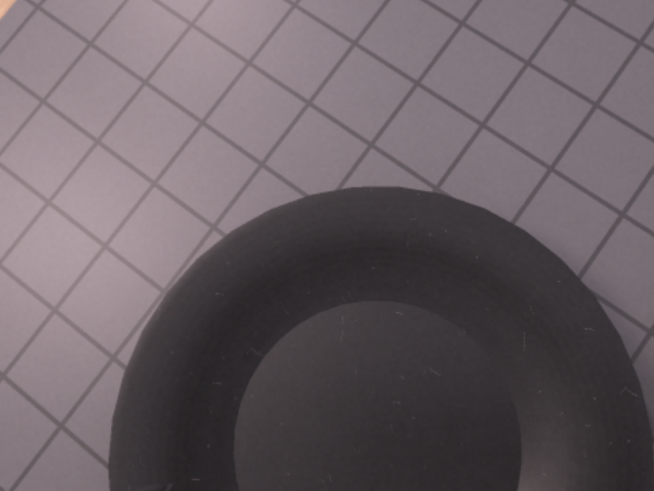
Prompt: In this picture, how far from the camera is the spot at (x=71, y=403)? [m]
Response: about 0.204 m

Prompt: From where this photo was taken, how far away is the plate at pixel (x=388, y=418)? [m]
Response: about 0.183 m

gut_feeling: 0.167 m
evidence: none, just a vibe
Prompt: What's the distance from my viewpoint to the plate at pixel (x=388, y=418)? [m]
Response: about 0.183 m

